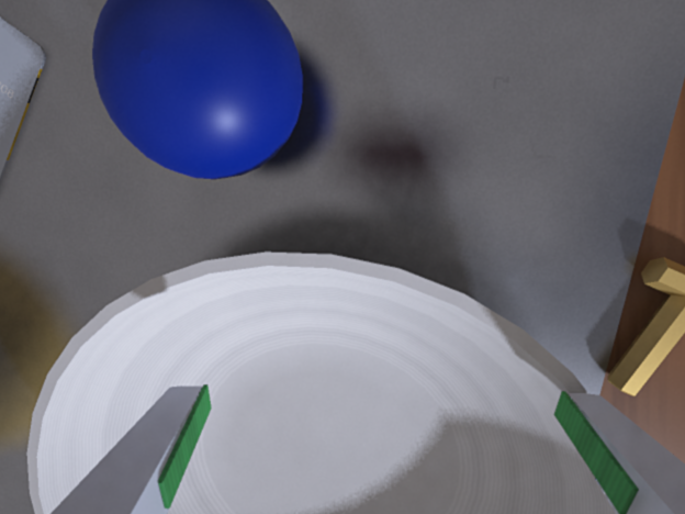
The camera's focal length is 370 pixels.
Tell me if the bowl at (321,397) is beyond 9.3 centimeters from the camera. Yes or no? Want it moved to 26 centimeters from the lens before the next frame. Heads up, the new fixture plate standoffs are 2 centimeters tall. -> Yes
